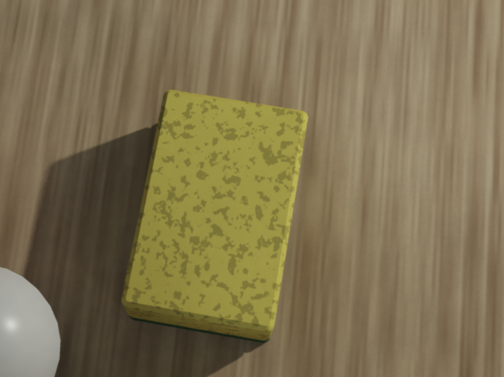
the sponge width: 6.2 cm
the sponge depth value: 40.3 cm
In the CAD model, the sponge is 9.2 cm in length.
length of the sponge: 9.2 cm
